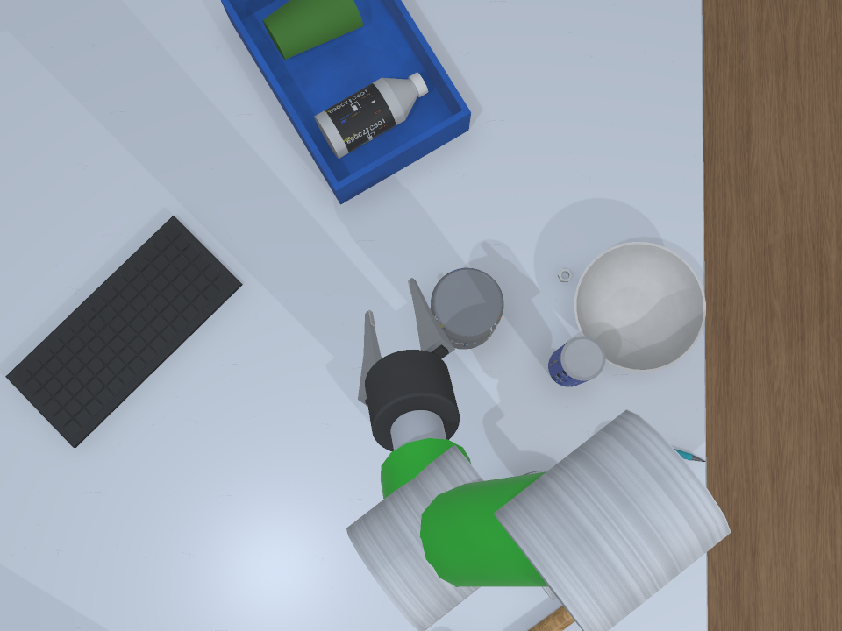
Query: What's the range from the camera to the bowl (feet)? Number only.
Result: 4.4
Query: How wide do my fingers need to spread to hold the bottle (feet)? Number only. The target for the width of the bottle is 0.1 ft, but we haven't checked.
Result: 0.2
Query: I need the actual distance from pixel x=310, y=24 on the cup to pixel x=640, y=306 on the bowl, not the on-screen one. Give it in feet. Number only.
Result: 1.9
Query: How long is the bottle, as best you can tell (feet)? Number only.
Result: 0.5
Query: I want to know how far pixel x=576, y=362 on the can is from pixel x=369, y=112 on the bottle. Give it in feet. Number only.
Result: 1.4
